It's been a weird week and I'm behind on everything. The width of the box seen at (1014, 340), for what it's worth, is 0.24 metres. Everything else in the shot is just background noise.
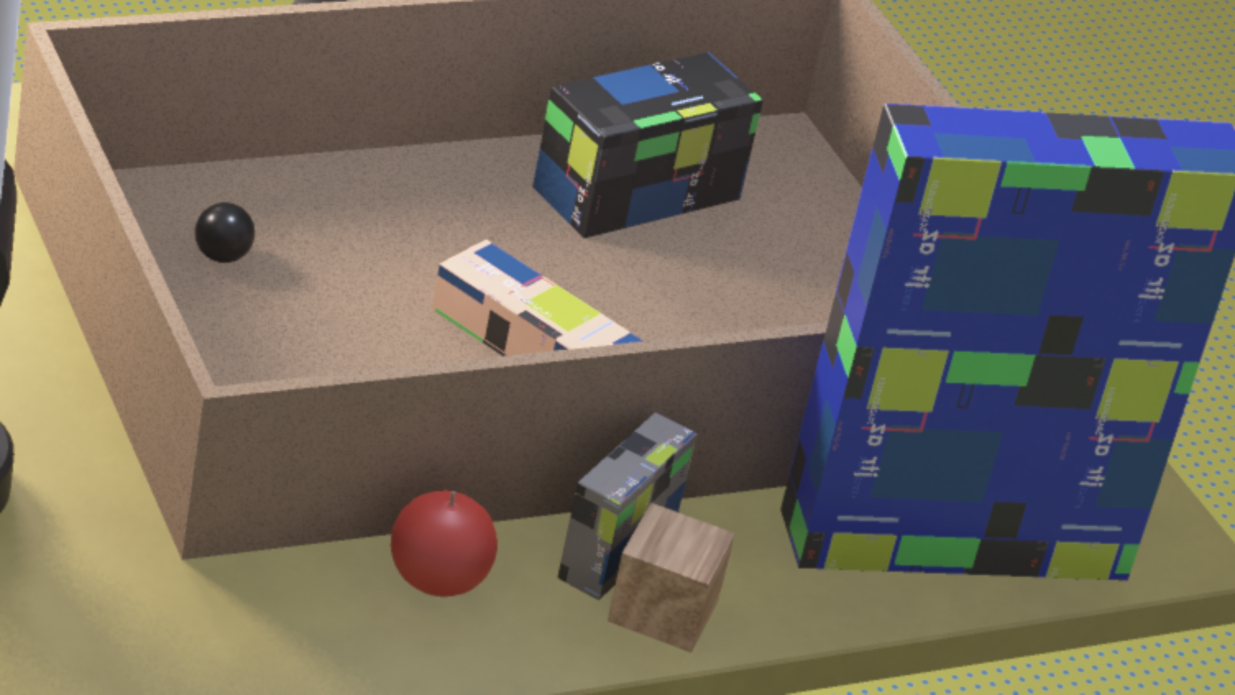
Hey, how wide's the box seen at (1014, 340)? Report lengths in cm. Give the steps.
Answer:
Actual span ≈ 24.0 cm (as stated)
There's nothing to calculate: the width is 24.0 cm.
